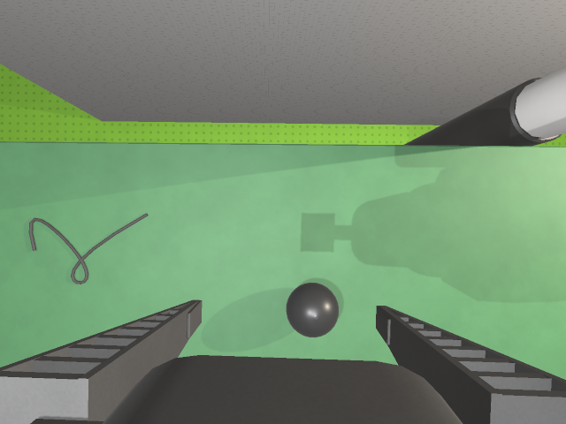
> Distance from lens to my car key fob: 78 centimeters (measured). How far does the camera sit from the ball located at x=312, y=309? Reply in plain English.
The ball located at x=312, y=309 sits 36.3 centimeters from the camera.
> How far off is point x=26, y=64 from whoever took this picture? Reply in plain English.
In camera coordinates, point x=26, y=64 has a depth of 80 centimeters.
